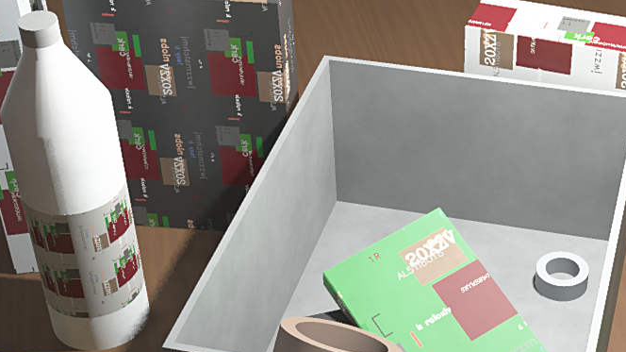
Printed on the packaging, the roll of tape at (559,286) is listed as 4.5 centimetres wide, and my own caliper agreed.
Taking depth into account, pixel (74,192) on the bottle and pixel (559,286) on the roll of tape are 41.4 centimetres apart.
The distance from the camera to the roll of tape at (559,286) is 114.1 centimetres.
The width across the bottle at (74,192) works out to 8.1 centimetres.
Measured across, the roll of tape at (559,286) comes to 4.5 centimetres.
